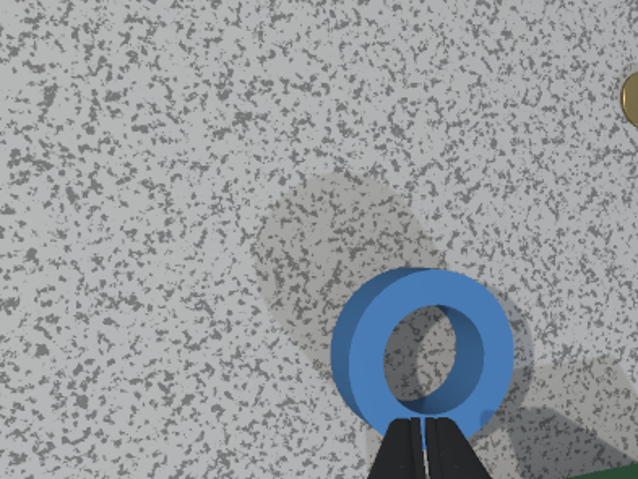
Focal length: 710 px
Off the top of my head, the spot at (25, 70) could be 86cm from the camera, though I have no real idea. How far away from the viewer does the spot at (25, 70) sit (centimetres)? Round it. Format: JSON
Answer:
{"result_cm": 19}
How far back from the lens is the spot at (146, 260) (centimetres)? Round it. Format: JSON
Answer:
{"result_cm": 20}
